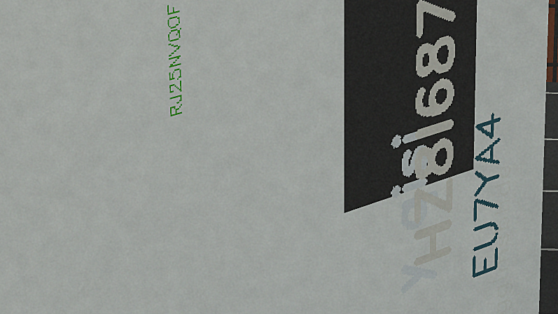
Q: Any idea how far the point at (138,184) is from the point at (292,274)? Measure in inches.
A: Around 1.3 inches
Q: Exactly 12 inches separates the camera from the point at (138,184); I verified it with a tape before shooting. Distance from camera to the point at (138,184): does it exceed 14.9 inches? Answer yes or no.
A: No
